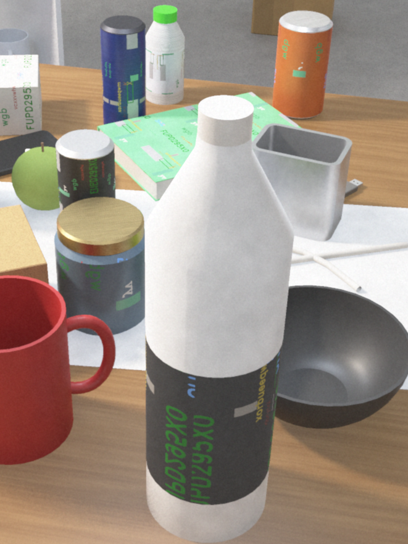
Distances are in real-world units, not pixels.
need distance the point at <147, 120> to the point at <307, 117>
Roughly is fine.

about 21 cm

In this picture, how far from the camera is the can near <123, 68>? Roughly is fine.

about 109 cm

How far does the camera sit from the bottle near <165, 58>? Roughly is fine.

about 118 cm

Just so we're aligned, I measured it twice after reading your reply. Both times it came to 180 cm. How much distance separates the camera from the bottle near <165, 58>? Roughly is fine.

180 cm

